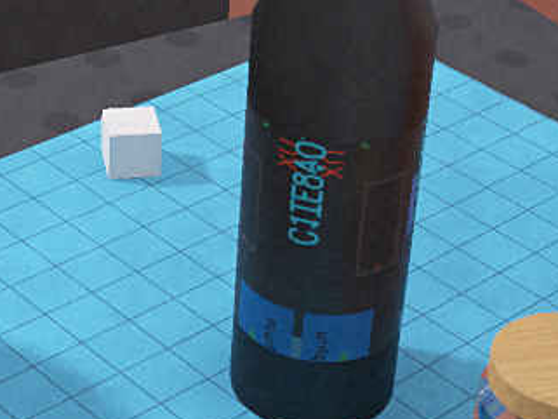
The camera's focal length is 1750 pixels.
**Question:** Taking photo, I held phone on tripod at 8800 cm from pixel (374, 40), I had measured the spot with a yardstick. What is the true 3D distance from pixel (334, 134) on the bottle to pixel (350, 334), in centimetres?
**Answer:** approx. 10.1 cm

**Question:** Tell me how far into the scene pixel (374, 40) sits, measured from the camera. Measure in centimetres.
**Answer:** It looks closer to 68 cm, so I'd double-check that 8800 cm.

